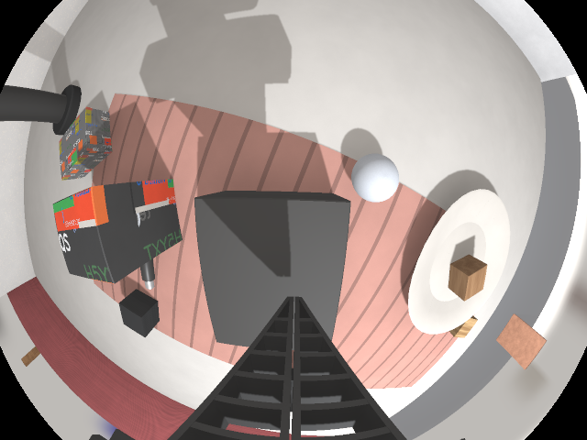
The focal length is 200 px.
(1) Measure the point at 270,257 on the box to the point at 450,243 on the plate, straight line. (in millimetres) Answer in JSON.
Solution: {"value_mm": 203}
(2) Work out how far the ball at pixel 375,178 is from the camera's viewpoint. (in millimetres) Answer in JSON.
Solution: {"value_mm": 132}
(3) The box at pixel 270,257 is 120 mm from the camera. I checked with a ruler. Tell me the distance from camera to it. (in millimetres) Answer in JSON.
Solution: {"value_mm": 120}
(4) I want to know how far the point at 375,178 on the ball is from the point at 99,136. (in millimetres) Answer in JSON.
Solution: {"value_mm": 292}
